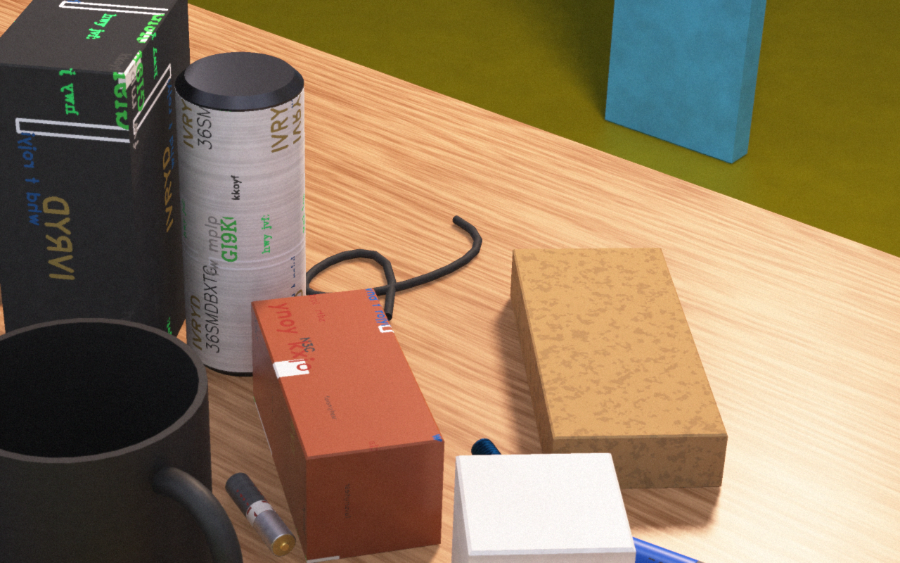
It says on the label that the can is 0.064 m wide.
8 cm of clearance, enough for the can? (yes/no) yes
